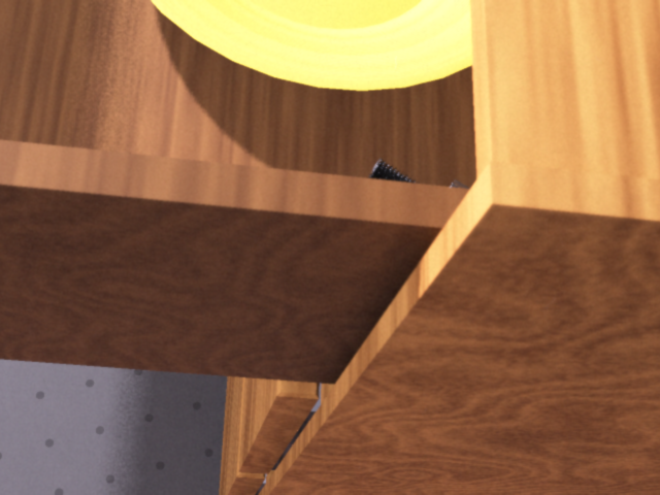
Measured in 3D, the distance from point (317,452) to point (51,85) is 134 millimetres.
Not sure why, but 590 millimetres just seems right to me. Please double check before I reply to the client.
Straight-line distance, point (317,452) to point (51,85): 134 millimetres.
